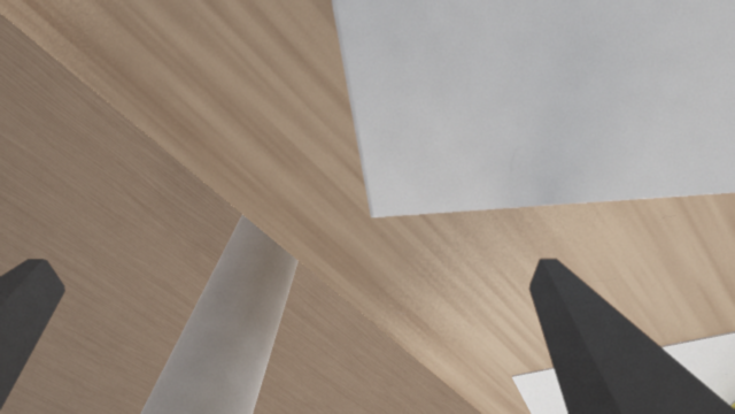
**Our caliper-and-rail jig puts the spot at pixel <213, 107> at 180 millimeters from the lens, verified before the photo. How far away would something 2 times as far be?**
360 millimeters

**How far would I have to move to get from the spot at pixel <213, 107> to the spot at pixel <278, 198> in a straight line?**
50 millimeters

